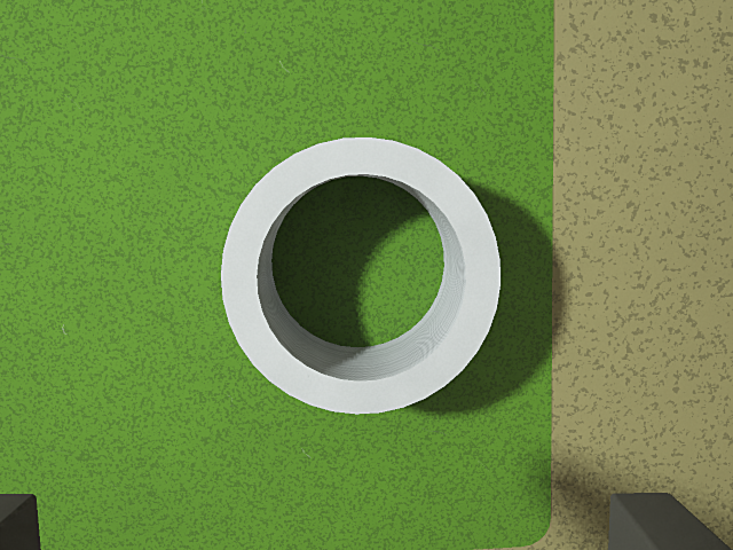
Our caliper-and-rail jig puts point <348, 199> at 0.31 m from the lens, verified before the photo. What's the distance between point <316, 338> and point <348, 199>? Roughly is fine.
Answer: 0.07 m.
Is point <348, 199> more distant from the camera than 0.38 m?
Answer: No.
